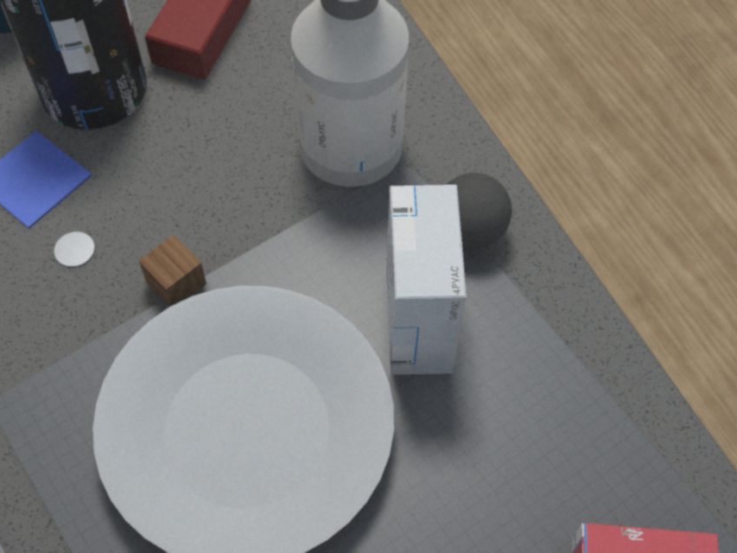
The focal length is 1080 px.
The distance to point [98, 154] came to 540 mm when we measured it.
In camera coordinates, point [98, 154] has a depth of 540 mm.
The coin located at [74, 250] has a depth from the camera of 511 mm.
